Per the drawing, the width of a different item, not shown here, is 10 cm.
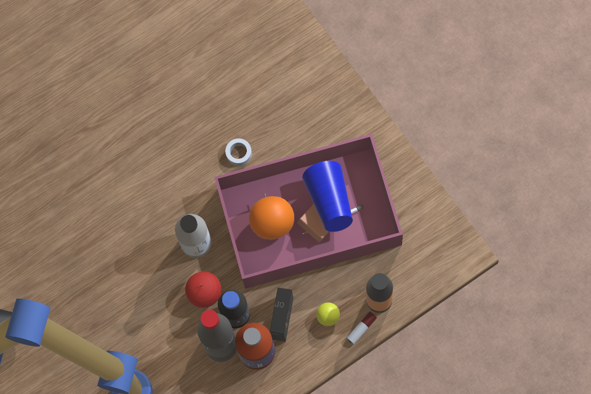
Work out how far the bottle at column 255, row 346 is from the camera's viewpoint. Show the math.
Real size ≈ 6.5 cm
Endpoints: (237, 352), (272, 340)
Size in pixels = √((272 - 237)² + (352 - 340)²) = 37 px
Focal length ≈ 1700 px
Depth = focal length · real size / size in pixels = 1700 · 6.5 / 37 = 298.6 cm
